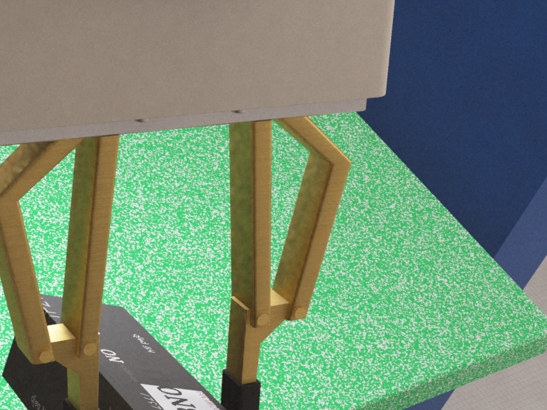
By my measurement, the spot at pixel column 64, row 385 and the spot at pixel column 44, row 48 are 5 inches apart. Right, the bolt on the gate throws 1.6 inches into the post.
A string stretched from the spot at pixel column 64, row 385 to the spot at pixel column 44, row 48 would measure 5 inches.
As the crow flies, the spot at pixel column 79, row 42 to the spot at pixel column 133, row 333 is 5.4 inches.
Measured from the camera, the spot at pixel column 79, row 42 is 13.2 inches away.
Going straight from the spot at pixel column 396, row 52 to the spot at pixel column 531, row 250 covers 8.2 inches.
